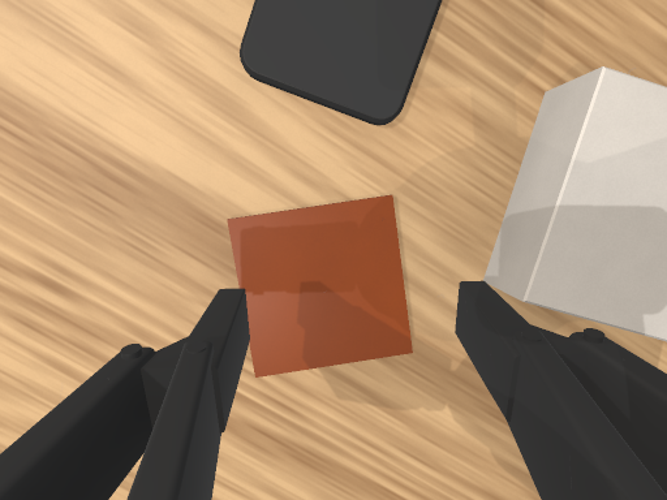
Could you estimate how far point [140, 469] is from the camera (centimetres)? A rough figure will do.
Approximately 7 cm.

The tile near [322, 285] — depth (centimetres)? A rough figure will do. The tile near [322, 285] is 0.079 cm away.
That 0.079 cm doesn't fit this picture. I'd estimate 19 cm.

